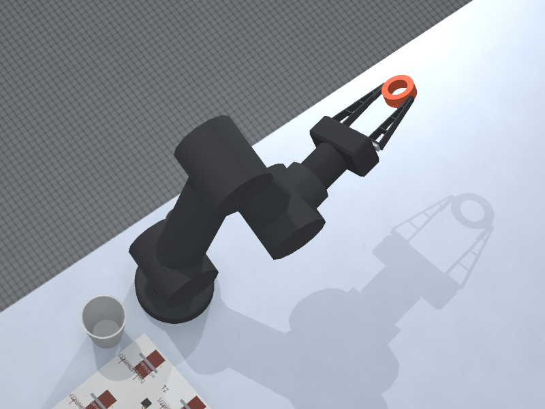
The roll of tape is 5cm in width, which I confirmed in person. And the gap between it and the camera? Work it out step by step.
Actual span = 5.0 cm (given)
Opposite edges: (383, 98), (413, 82)
Span in pixels = √((413 − 383)² + (98 − 82)²) = 34 px
Focal length ≈ 1560 px
Depth = focal length × actual span ÷ span in pixels = 1560 × 5.0 ÷ 34 = 229.4 cm
